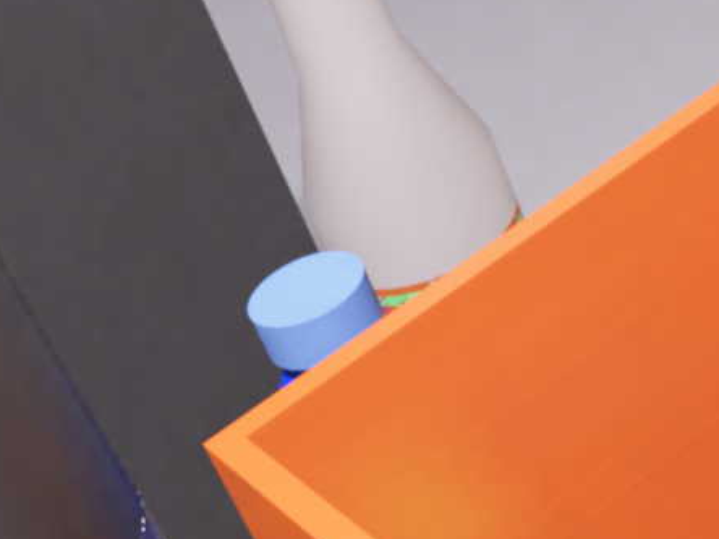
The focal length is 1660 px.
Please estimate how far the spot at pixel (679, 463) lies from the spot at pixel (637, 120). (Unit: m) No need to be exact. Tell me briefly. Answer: 2.13 m
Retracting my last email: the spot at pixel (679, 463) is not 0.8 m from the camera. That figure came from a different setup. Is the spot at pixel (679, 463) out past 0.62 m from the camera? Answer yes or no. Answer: no
